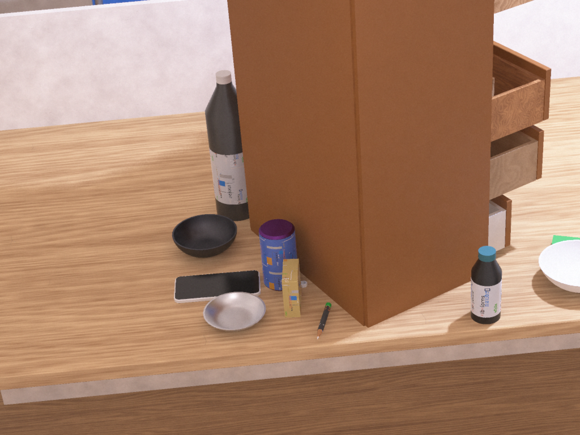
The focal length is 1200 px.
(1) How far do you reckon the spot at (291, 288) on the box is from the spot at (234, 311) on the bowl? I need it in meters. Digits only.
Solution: 0.13
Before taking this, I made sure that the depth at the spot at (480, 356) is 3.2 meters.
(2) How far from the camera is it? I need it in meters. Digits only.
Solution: 3.2
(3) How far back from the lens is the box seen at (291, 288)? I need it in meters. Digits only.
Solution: 2.04
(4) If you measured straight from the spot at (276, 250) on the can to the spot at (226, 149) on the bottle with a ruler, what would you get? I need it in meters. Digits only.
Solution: 0.27
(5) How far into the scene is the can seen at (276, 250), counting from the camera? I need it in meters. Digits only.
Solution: 2.09
